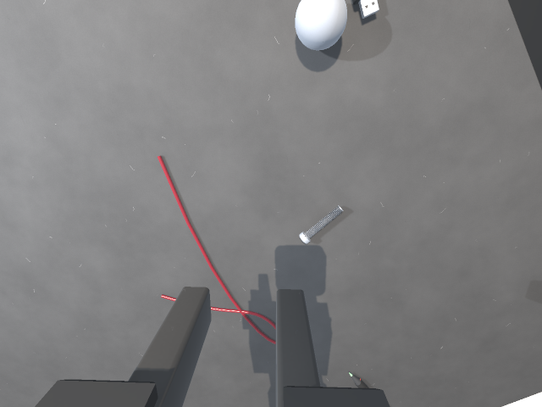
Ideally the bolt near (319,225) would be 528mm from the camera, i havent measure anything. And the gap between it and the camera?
246mm

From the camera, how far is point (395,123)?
220mm

